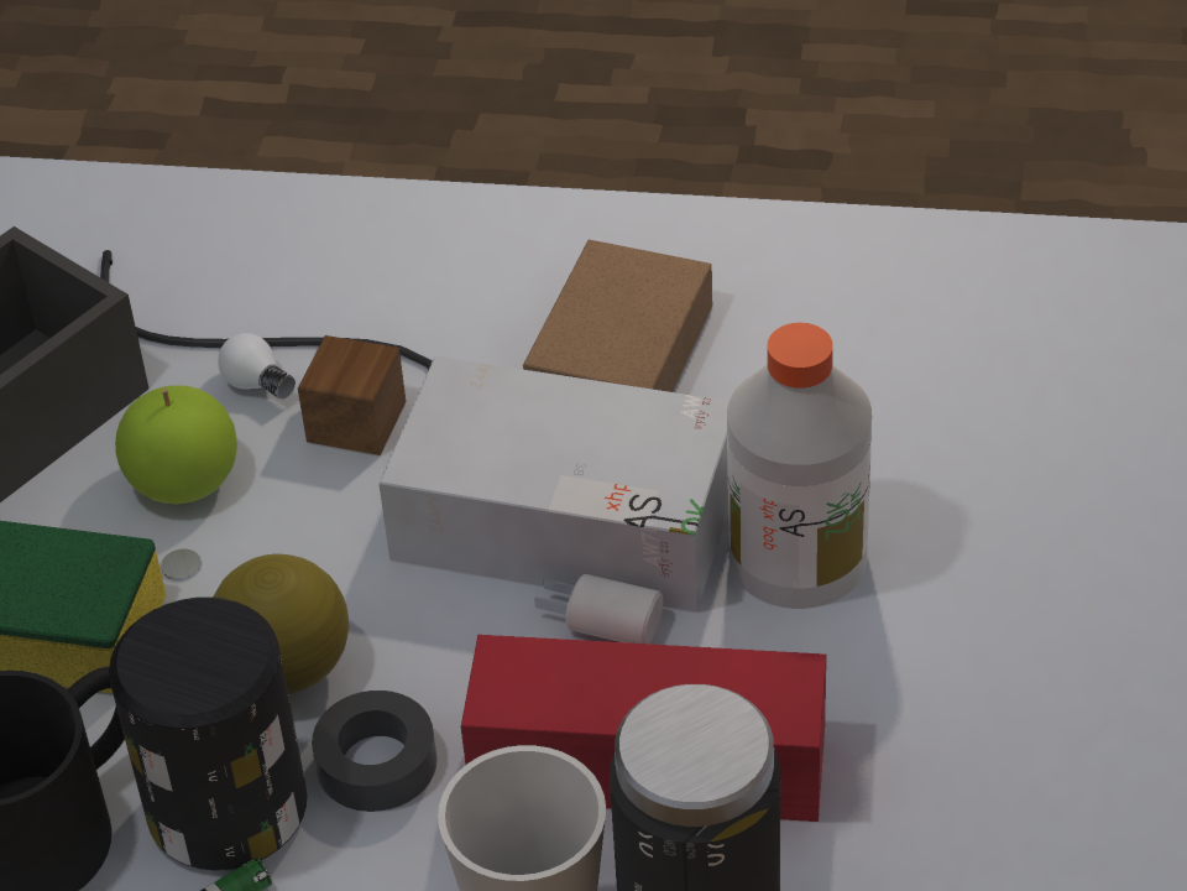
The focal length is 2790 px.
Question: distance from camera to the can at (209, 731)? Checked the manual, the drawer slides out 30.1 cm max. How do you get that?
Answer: Actual span ≈ 7.3 cm
Edge pixels: (129, 754), (291, 712)
Span in pixels = √((291 - 129)² + (754 - 712)²) = 167 px
Depth = focal length · actual span / span in pixels = 2790 · 7.3 / 167 = 122.0 cm
